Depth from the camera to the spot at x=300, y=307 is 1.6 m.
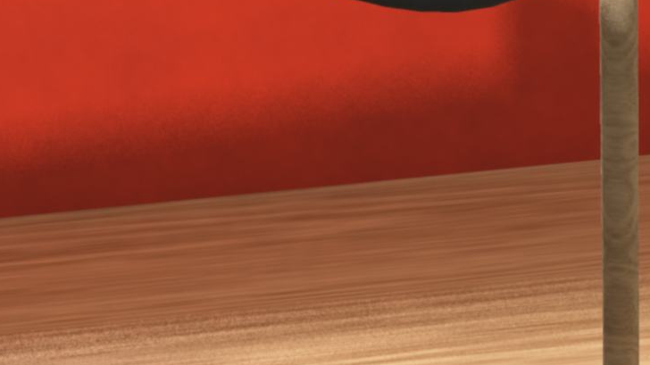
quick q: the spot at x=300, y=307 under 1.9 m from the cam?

Yes

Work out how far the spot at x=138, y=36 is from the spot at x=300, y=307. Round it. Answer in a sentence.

It comes to 0.2 m.

